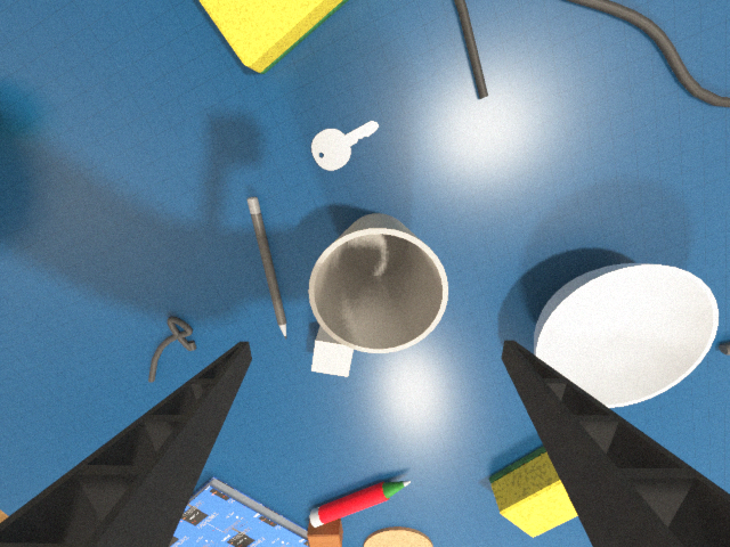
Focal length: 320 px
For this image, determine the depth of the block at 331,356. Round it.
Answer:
27 centimetres
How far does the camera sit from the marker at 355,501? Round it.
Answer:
37 centimetres
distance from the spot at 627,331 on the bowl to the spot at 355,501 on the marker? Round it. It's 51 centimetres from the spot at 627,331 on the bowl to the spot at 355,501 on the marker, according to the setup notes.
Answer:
51 centimetres
